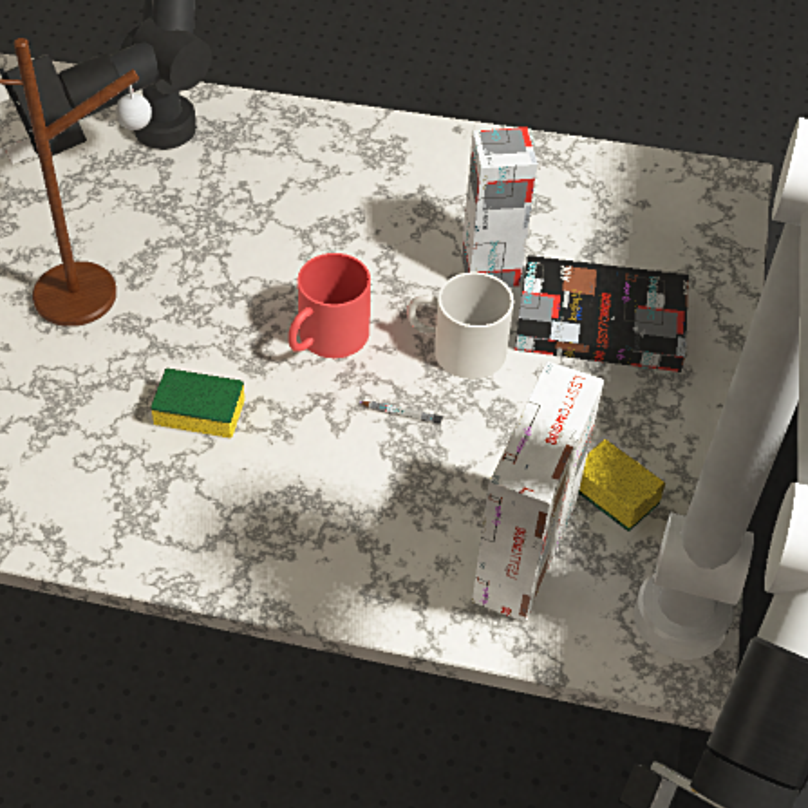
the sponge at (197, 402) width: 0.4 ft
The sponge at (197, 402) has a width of 0.4 ft.
